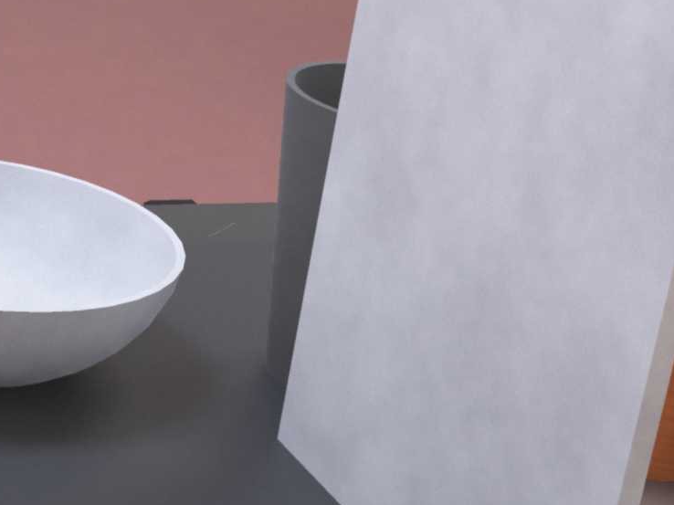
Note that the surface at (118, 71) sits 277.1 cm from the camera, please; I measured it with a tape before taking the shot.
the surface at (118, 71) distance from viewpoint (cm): 277.1
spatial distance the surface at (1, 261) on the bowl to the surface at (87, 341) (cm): 8.8
